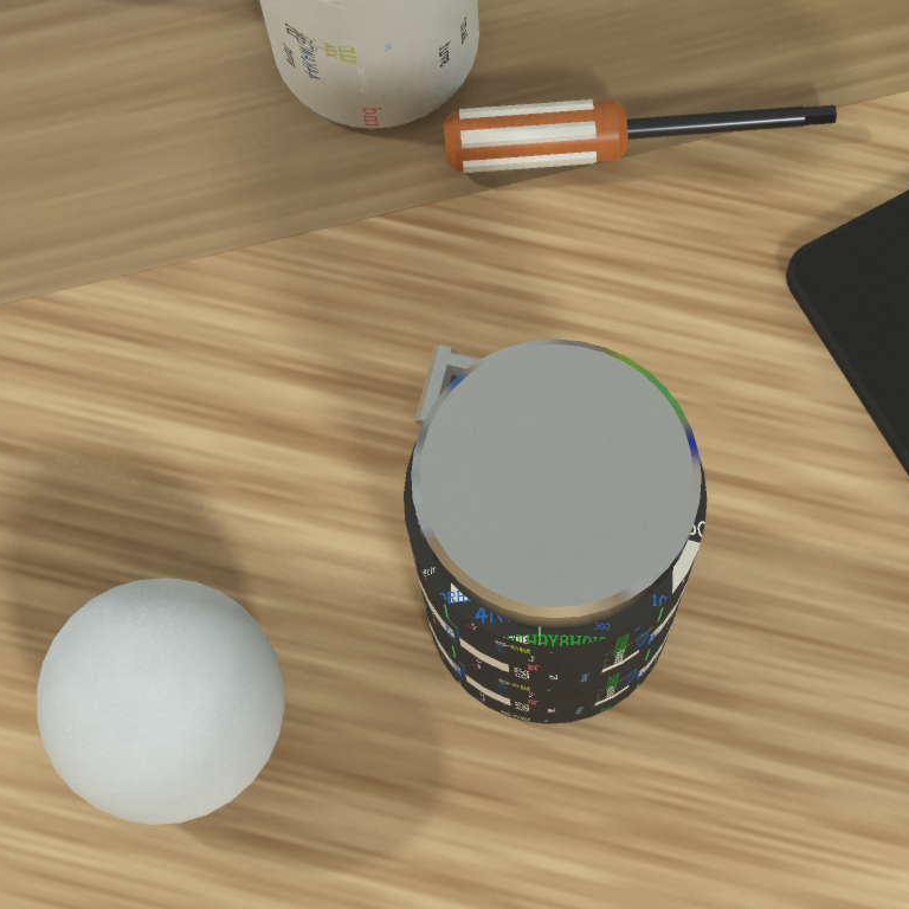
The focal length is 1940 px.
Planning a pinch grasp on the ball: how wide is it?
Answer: 6.5 centimeters
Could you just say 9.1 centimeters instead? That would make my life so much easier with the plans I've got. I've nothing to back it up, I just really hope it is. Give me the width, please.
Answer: 6.5 centimeters
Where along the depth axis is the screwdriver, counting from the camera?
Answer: 59.3 centimeters
